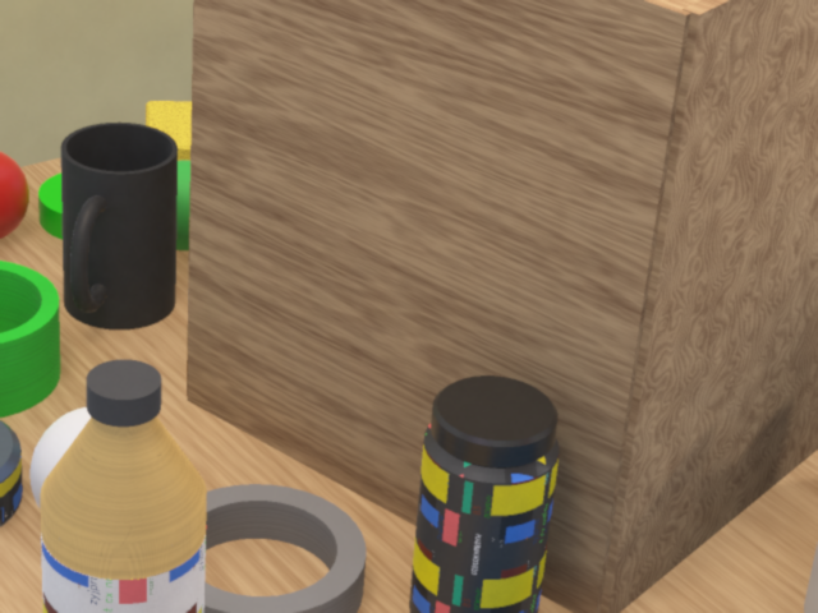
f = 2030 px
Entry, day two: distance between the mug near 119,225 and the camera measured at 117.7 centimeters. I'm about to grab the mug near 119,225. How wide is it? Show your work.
Distance = 117.7 cm (given)
Edges: (63, 226), (175, 226)
Apparent span = 175 − 63 = 112 px
Physical span = distance × apparent span / focal length = 117.7 × 112 / 2030 = 6.5 cm
